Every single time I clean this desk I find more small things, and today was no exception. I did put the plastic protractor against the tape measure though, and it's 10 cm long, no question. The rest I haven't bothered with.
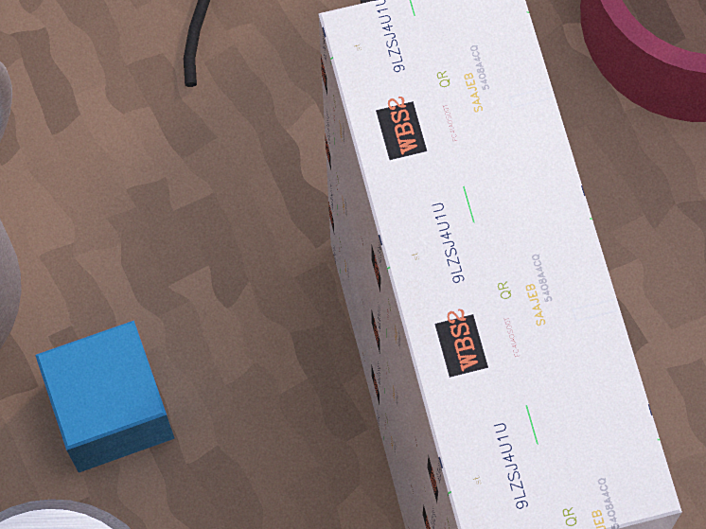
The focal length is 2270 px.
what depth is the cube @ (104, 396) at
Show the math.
Actual size ≈ 3.6 cm
Edges: (55, 414), (153, 380)
Size in pixels = √((153 - 55)² + (414 - 380)²) = 104 px
Depth = focal length · actual size / size in pixels = 2270 · 3.6 / 104 = 78.6 cm
